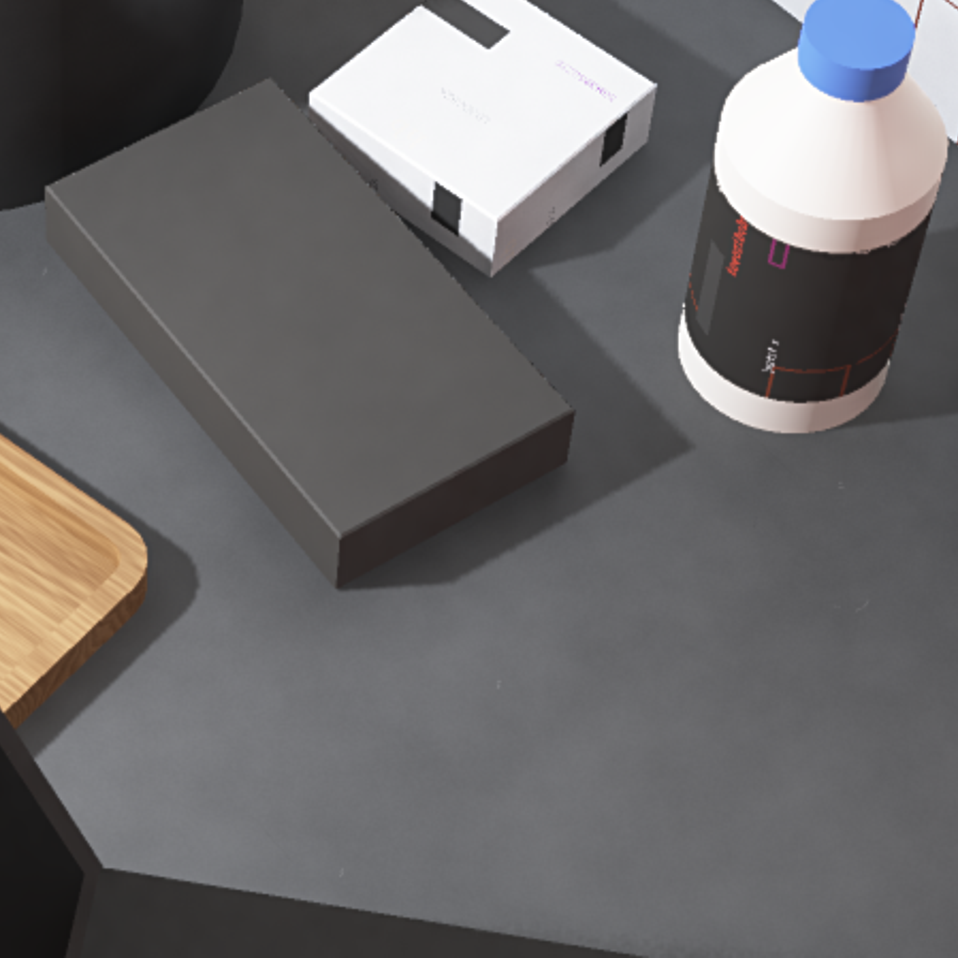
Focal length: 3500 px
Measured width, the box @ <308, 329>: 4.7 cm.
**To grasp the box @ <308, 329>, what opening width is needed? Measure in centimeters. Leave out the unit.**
4.7

